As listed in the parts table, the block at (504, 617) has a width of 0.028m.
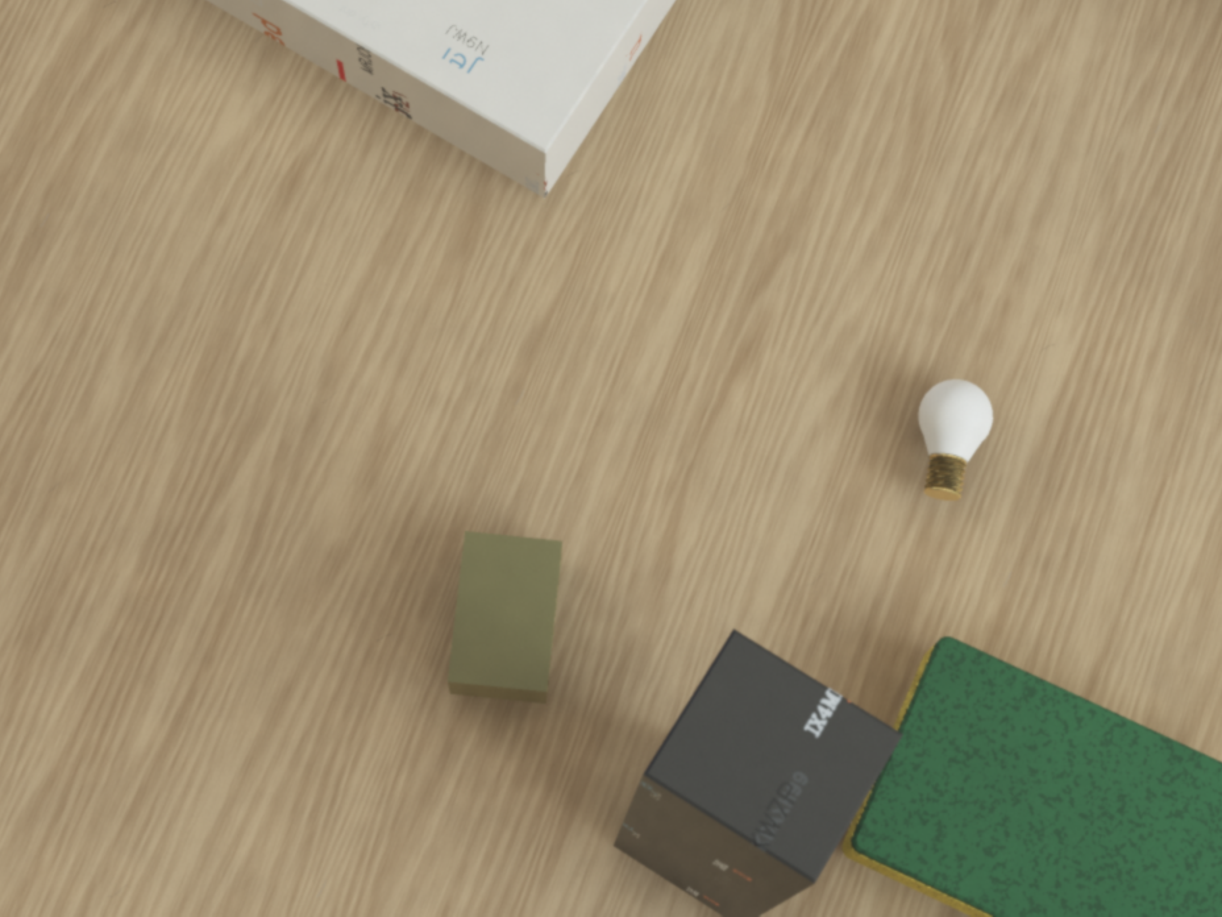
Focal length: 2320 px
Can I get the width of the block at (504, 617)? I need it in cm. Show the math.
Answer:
Actual span = 2.8 cm (given)
No estimate is needed, so the answer is 2.8 cm.
